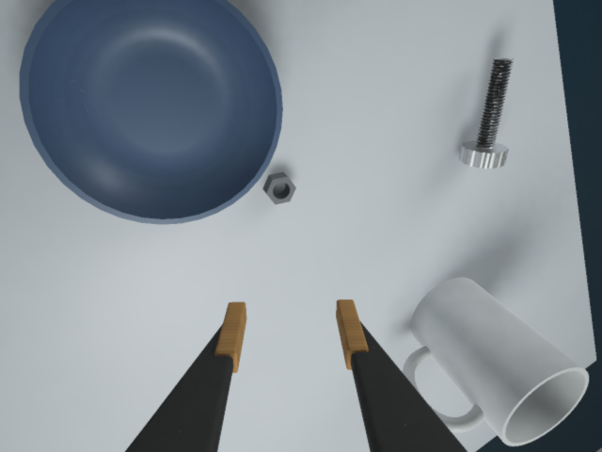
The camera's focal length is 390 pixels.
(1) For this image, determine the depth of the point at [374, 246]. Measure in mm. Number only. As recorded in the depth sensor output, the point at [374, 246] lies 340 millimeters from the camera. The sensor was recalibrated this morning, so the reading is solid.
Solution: 340
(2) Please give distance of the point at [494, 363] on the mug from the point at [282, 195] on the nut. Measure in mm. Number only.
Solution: 219
